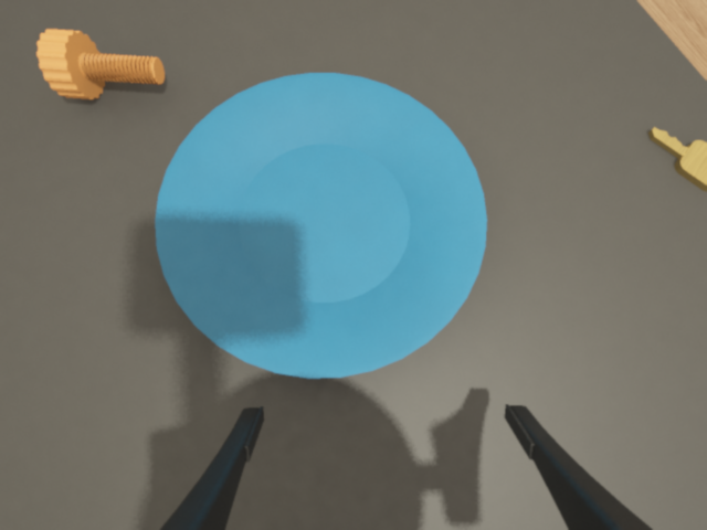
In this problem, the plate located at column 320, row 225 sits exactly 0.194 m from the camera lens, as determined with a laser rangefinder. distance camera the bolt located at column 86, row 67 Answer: Around 0.197 m.
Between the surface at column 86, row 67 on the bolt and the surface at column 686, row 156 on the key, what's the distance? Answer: Around 0.326 m.
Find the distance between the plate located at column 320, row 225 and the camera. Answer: 0.194 m.
